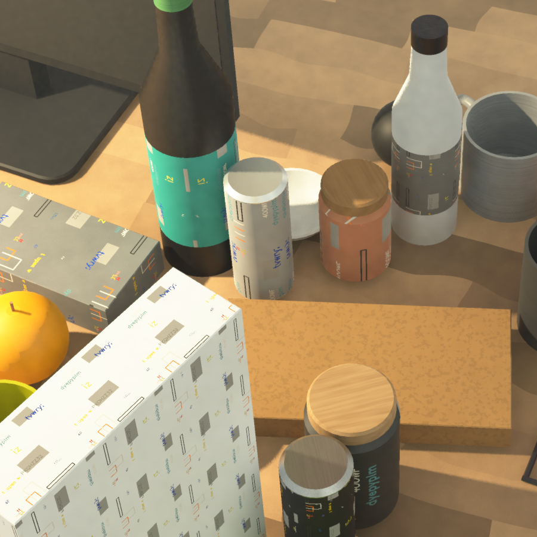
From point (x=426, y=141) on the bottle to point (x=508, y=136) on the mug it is 0.17 m.
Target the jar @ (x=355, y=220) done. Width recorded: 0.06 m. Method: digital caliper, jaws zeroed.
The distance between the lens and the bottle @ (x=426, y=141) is 1.28 m.
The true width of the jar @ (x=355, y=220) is 0.06 m.
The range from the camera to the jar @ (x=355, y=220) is 1.29 m.
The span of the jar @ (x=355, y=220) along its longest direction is 0.11 m.
